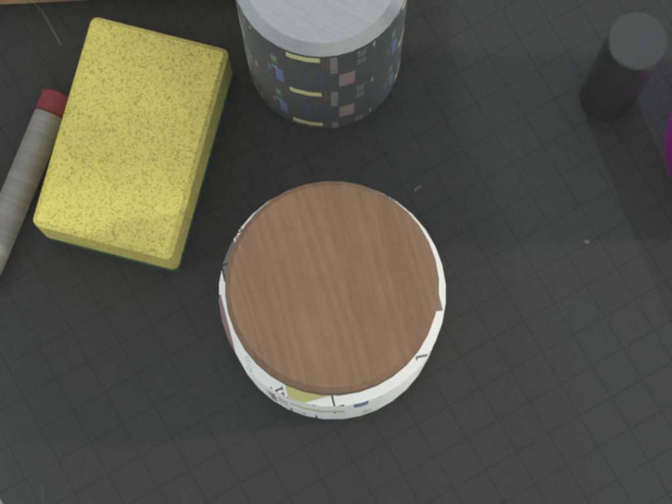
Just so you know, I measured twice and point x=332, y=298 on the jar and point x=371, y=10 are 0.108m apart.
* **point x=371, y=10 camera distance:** 0.653m
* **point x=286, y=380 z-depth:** 0.659m
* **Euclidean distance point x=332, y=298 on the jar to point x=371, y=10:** 0.108m
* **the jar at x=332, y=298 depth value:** 0.663m
